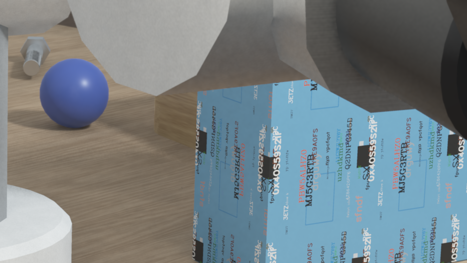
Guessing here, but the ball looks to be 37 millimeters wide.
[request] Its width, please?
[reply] around 42 millimeters
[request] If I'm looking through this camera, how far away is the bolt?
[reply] around 1281 millimeters
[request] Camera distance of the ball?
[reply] around 1107 millimeters
